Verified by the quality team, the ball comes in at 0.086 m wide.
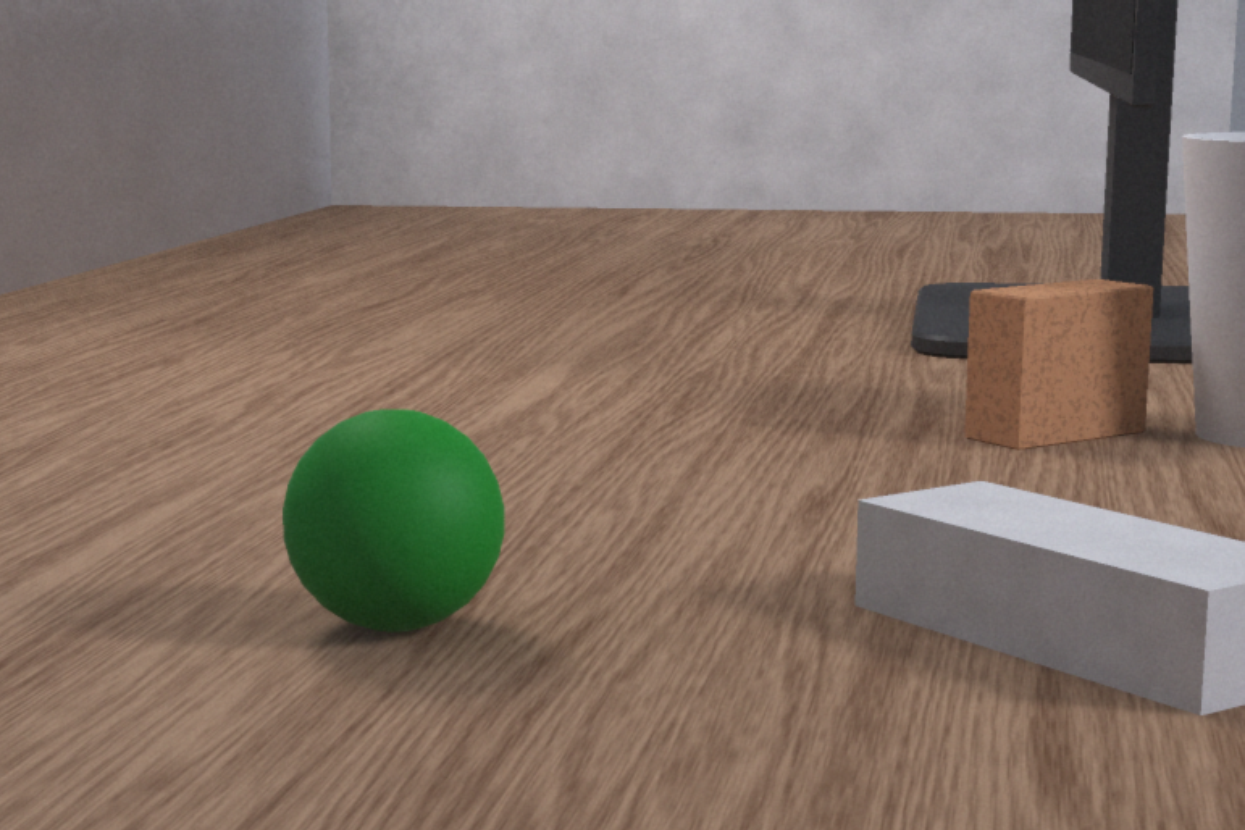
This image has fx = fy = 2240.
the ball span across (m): 0.086
